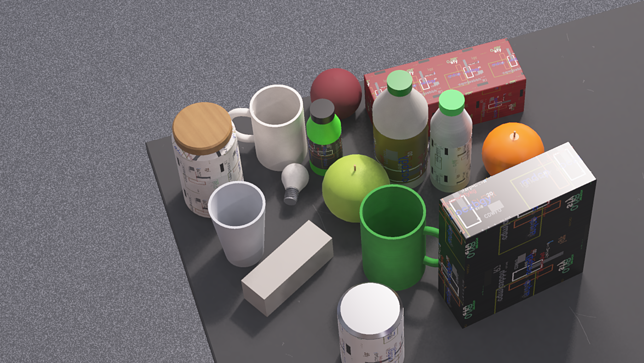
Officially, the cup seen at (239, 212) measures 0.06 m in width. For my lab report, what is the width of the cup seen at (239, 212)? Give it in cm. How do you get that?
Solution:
Physical span = 6.0 cm, as given
No estimate is needed, so the answer is 6.0 cm.
